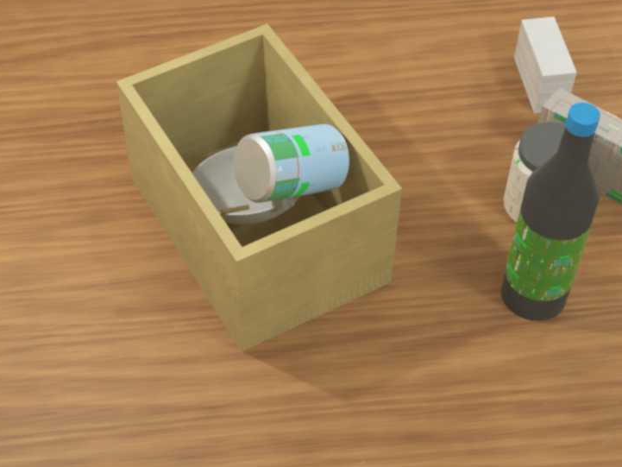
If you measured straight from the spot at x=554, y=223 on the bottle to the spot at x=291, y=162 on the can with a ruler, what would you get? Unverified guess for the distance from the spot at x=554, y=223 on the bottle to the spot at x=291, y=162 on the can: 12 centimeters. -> About 28 centimeters, straight-line.
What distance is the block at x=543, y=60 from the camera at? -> It's 155 centimeters away.
